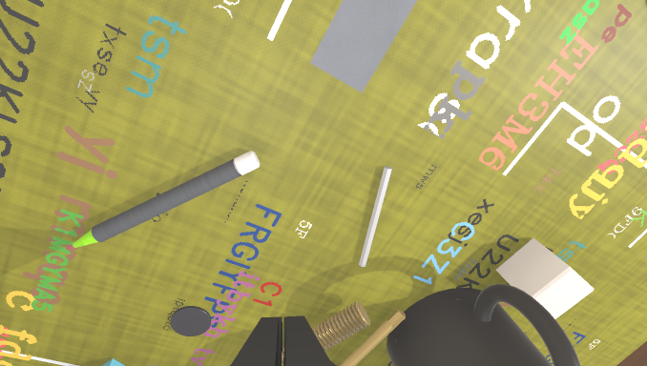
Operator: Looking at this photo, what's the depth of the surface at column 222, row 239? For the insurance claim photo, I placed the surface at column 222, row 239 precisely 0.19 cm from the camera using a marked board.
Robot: 0.19 cm can't be right. It looks like about 0.188 m.
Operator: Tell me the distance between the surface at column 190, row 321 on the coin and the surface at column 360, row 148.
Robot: 0.146 m
